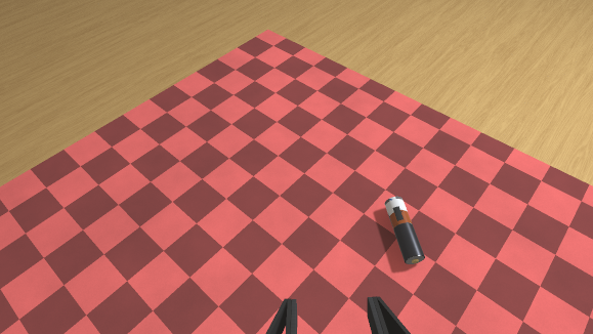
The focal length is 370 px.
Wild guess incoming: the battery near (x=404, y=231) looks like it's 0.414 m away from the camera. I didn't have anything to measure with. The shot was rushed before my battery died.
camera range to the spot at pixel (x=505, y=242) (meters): 0.274
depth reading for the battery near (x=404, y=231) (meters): 0.265
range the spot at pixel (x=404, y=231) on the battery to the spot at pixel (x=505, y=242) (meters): 0.079
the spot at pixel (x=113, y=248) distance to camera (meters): 0.274
